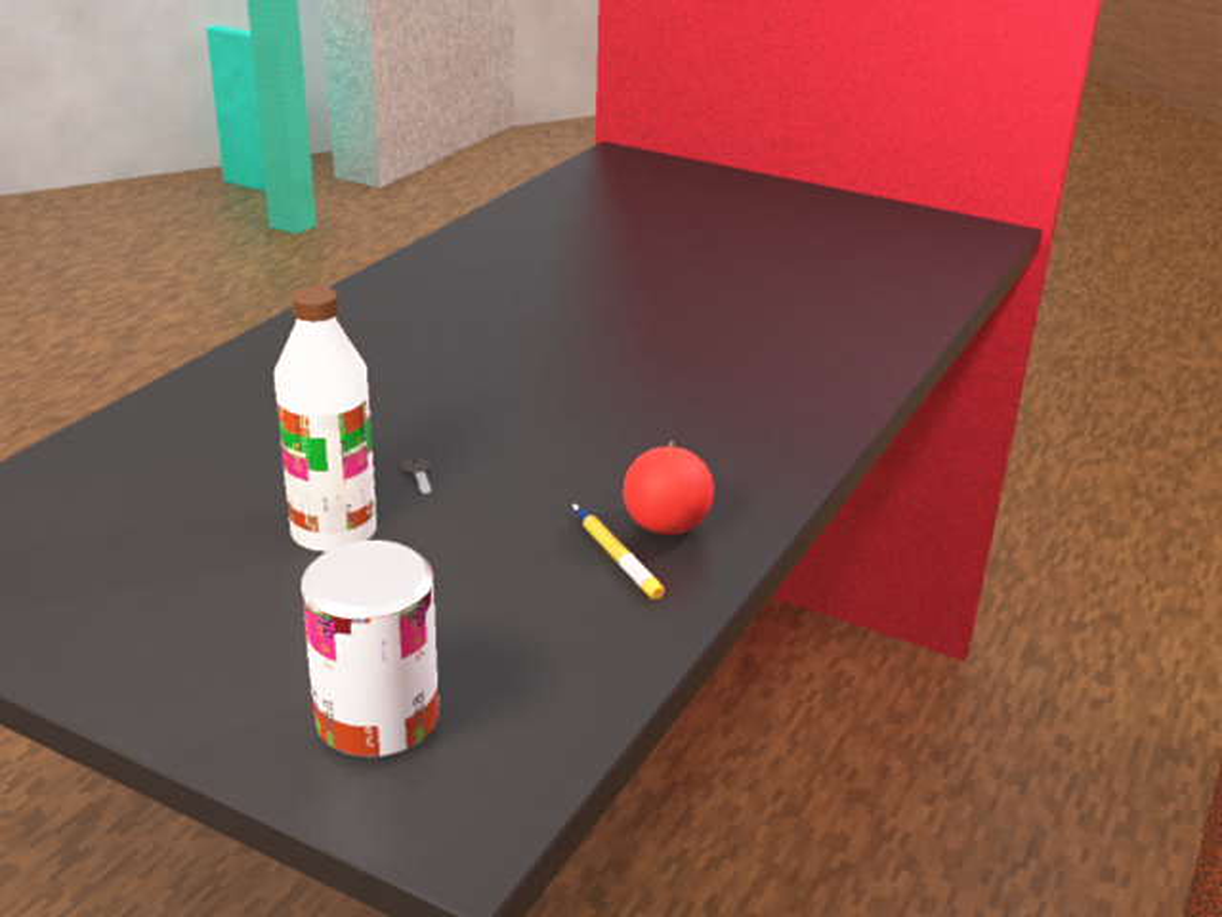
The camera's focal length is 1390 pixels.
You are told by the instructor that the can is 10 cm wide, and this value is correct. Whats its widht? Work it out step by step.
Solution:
Physical size ≈ 10.0 cm (your figure)
So the width is 10.0 cm.
